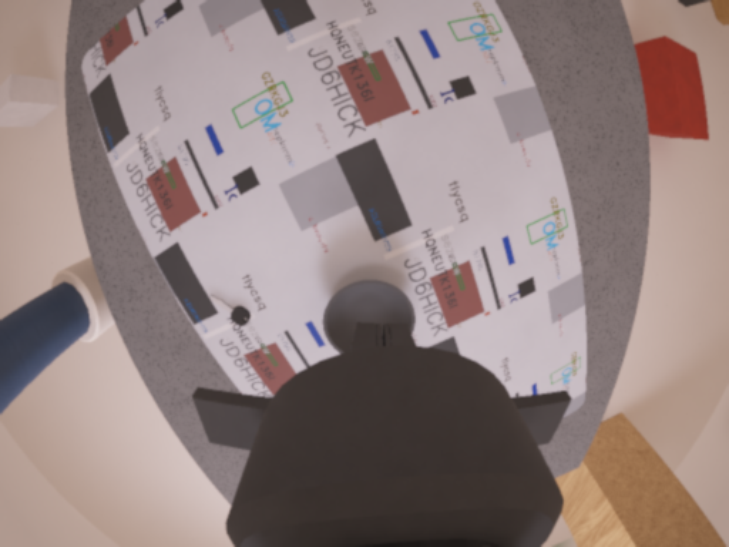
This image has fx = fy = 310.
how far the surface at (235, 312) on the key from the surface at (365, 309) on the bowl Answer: 118 mm
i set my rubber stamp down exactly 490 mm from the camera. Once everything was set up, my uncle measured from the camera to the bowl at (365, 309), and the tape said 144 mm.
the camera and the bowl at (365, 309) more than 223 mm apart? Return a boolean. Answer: false
